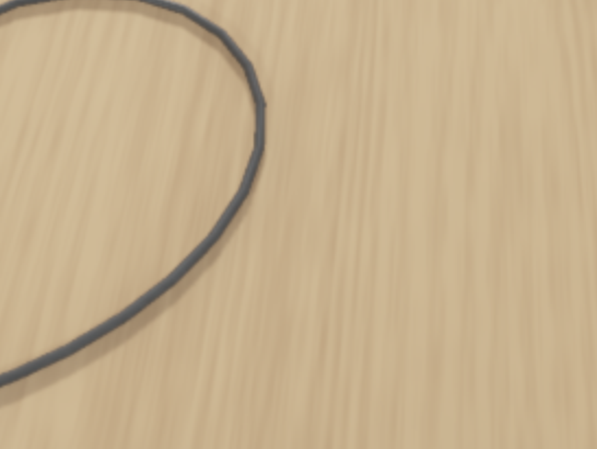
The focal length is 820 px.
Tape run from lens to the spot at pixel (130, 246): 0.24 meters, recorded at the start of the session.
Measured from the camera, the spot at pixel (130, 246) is 0.24 meters away.
